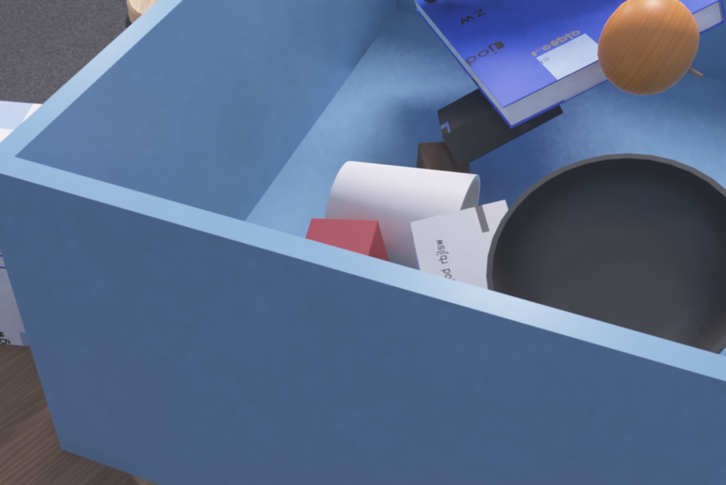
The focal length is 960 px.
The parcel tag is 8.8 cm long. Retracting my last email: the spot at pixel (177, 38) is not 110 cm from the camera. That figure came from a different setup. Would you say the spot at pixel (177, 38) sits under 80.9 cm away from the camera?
yes
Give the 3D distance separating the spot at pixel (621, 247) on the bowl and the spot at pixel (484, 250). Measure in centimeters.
9.3 cm
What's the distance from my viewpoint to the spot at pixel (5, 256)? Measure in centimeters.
The depth is 48 cm.
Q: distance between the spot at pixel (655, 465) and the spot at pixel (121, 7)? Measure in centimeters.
Roughly 271.7 cm in a straight line.
